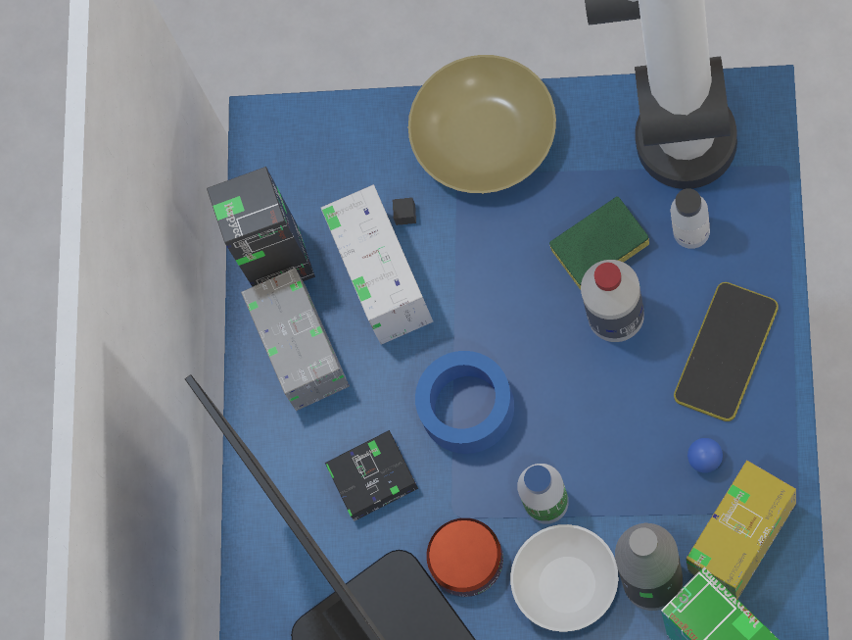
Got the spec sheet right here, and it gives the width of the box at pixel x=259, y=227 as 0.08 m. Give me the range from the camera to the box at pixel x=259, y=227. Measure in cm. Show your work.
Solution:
True size = 8.0 cm (given)
Edge pixels: (226, 245), (293, 220)
Size in the image = √((293 − 226)² + (245 − 220)²) = 72 px
Focal length ≈ 2640 px
Depth = focal length × true size / size in the image = 2640 × 8.0 / 72 = 293.3 cm
